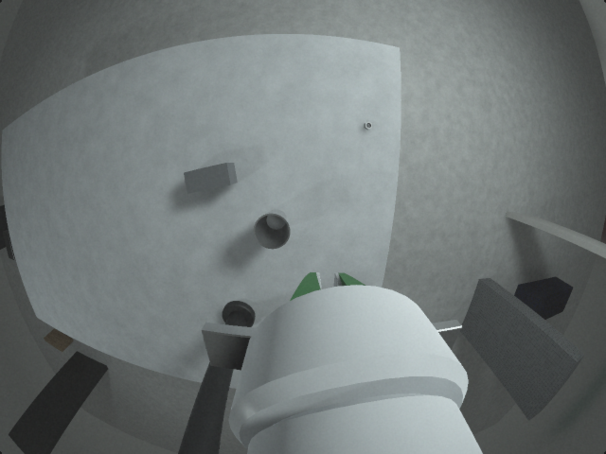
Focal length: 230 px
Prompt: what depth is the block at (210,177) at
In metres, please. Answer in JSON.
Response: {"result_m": 0.442}

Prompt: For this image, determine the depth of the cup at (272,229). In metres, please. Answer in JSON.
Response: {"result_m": 0.522}

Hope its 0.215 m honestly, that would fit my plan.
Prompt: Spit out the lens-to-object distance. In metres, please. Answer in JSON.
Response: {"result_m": 0.522}

